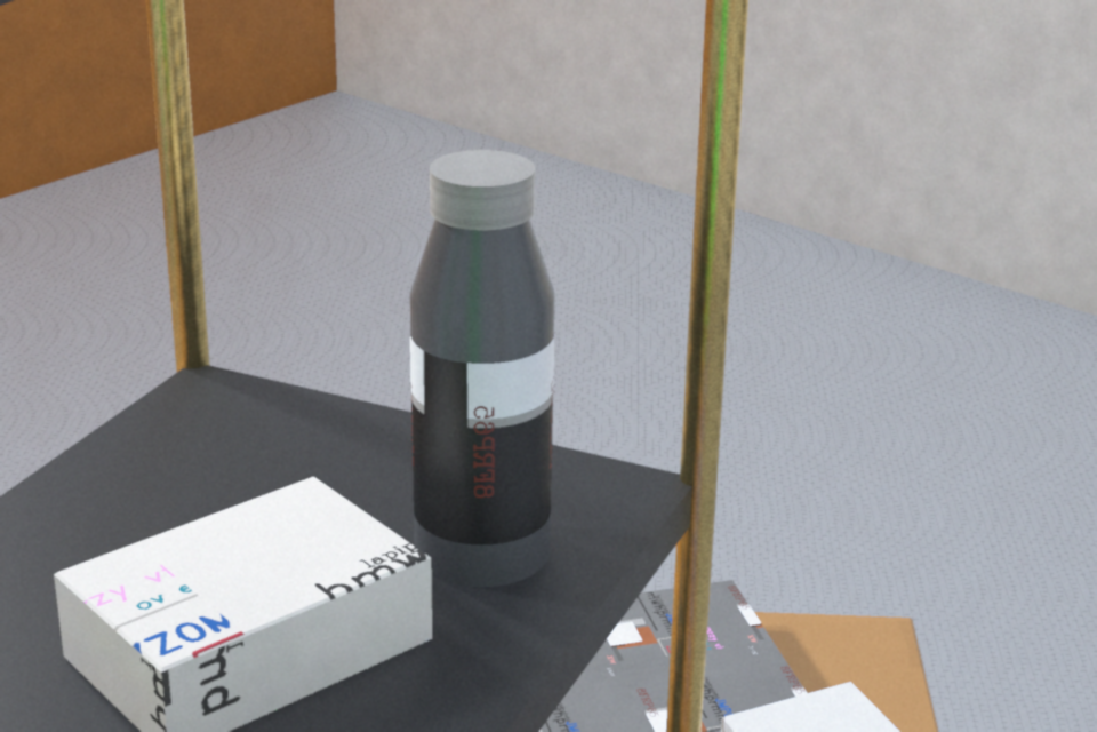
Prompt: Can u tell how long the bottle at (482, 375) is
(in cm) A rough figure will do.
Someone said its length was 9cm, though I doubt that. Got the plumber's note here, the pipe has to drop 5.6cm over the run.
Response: 13cm

